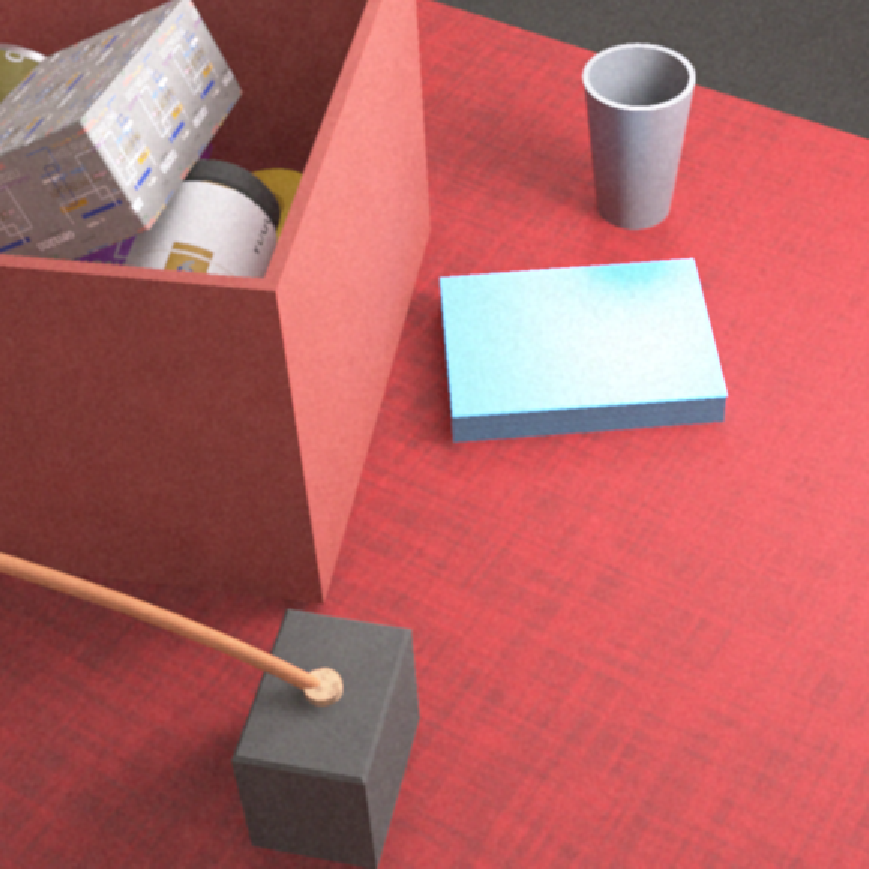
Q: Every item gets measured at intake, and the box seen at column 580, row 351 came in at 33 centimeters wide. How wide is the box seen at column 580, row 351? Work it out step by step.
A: Actual size = 33.0 cm, as given
No estimate is needed, so the answer is 33.0 cm.
